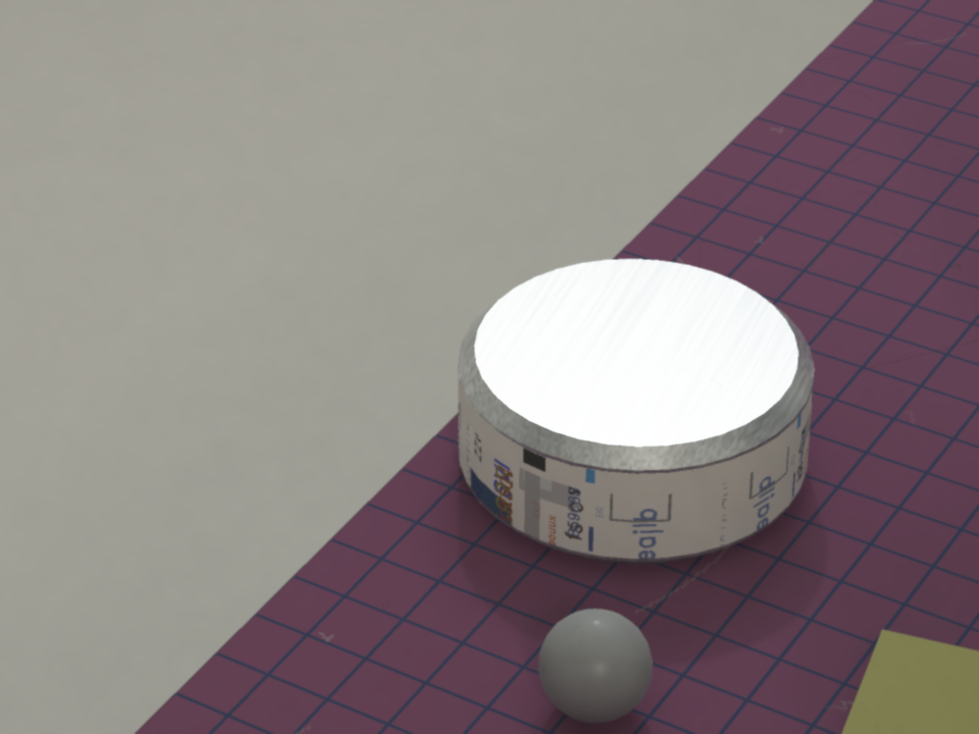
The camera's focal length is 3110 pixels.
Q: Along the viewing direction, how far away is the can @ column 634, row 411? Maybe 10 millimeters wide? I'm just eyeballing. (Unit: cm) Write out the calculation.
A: True size ≈ 8.3 cm
Edge pixels: (458, 411), (811, 411)
Size in the image = 811 - 458 = 353 px
Distance from the camera = focal length × true size / size in the image = 3110 × 8.3 / 353 = 73.1 cm
